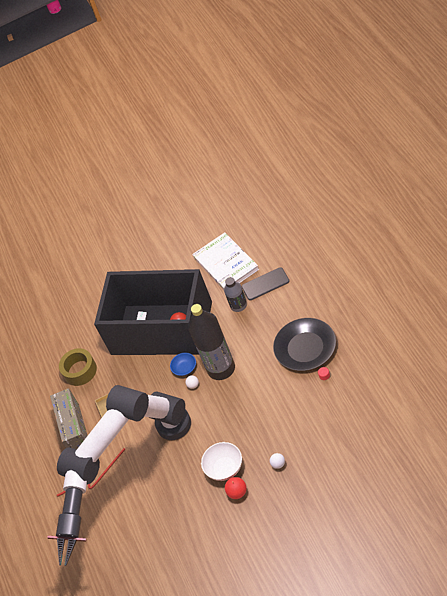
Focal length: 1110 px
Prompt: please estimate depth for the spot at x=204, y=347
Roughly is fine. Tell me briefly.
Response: 3.2 m.

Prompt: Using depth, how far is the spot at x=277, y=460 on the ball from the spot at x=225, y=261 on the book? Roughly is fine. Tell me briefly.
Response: Around 0.8 m.

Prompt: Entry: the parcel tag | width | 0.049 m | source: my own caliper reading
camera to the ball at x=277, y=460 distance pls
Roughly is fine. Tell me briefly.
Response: 3.1 m or so.

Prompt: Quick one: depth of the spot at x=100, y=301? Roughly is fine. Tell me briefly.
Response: That's 3.4 m.

